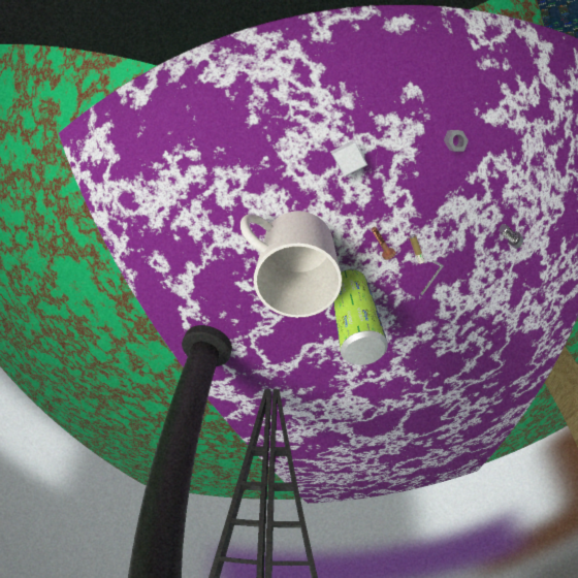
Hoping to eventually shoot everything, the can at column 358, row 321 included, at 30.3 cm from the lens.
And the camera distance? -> 29.3 cm
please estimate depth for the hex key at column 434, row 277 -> 38.3 cm
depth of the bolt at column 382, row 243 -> 34.7 cm
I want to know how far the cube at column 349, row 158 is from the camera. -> 27.5 cm
